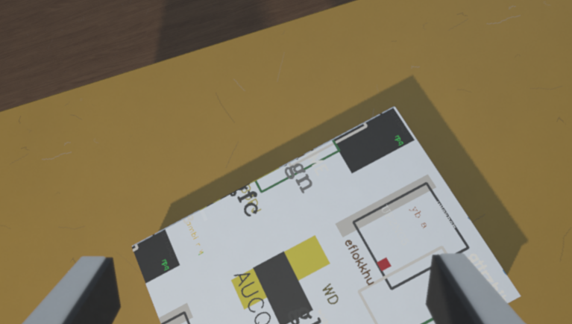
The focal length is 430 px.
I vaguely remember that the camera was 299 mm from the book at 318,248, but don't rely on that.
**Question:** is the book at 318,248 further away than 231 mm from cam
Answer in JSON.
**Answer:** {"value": true}

